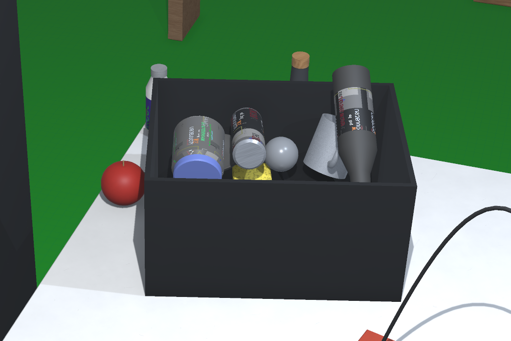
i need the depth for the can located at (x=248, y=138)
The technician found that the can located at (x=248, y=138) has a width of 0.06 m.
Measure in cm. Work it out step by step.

Physical size = 6.0 cm (from the question)
Edges: (232, 139), (263, 137)
Size in the image = sqrt((263 - 232)^2 + (139 - 137)^2) = 31 px
Focal length ≈ 1240 px
Depth = focal length * physical size / size in the image = 1240 * 6.0 / 31 = 240.0 cm
